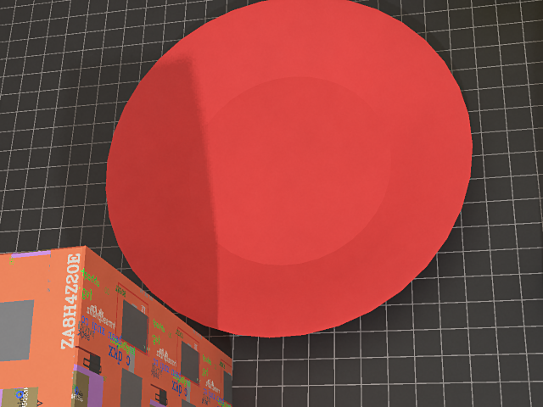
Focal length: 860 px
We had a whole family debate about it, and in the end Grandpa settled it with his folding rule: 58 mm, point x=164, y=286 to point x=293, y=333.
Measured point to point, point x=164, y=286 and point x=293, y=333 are 58 mm apart.
